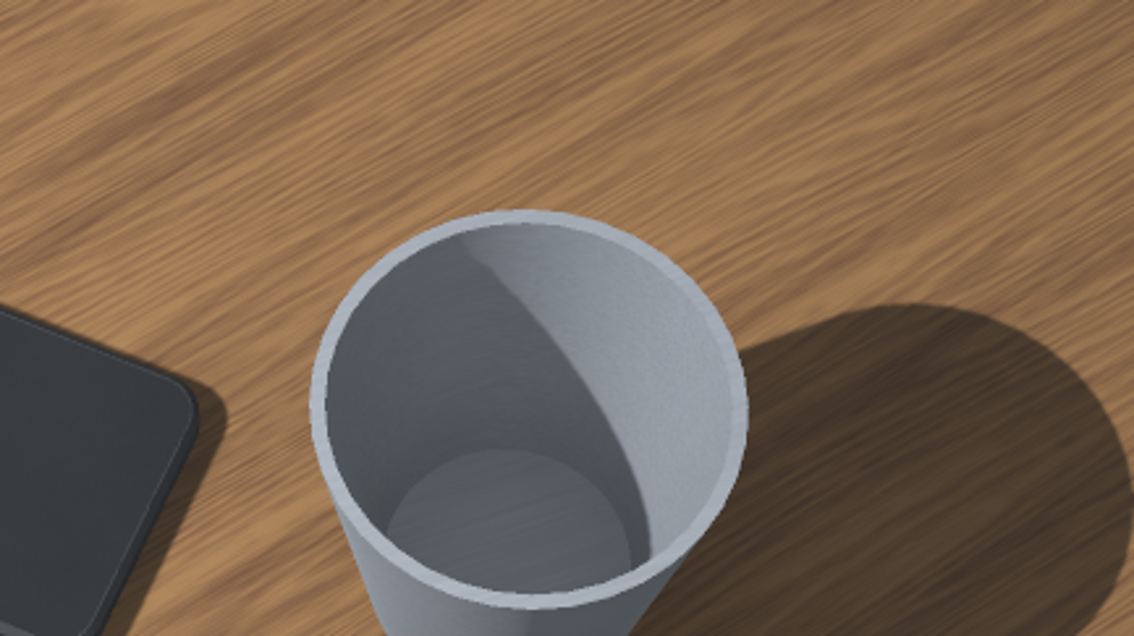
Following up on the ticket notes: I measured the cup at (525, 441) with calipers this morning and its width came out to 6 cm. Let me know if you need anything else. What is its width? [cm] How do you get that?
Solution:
Actual size ≈ 6.0 cm, as given
Answer: 6.0 cm
